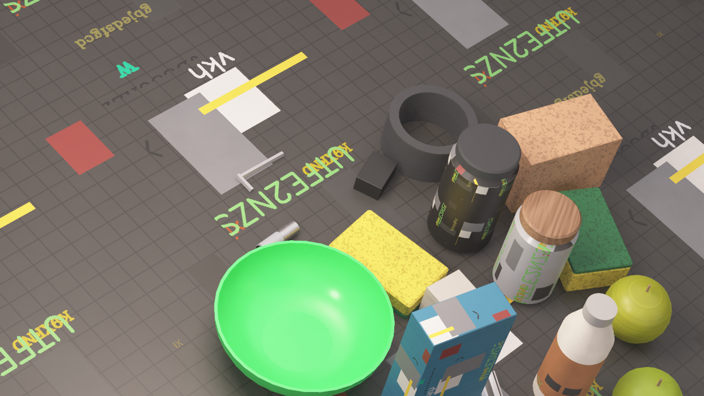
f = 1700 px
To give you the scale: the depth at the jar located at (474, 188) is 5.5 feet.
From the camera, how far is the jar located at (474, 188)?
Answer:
The distance between the lens and the jar located at (474, 188) is 5.5 feet.
